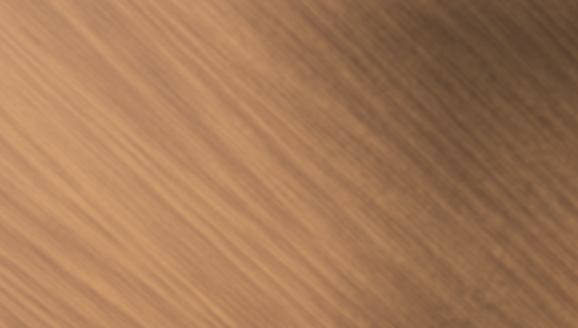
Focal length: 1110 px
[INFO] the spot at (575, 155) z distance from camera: 0.18 m
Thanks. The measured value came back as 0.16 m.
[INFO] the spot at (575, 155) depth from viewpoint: 0.16 m
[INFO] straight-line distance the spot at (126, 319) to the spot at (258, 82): 0.04 m
